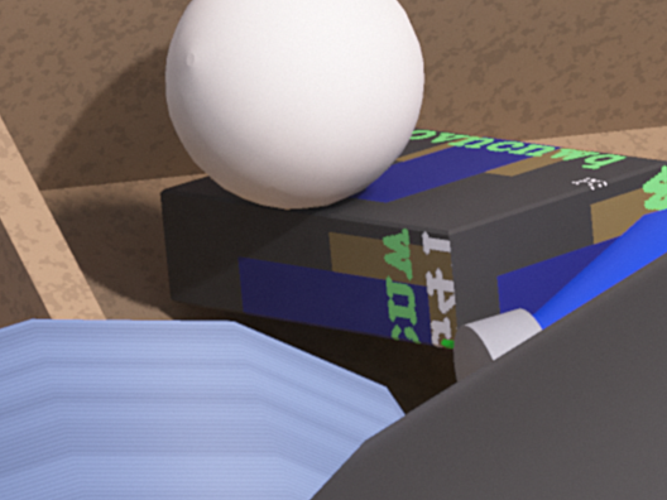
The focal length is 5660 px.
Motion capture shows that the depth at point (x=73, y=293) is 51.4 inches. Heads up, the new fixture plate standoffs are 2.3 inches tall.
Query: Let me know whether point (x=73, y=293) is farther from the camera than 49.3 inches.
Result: Yes.
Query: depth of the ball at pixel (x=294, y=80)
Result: 52.9 inches.
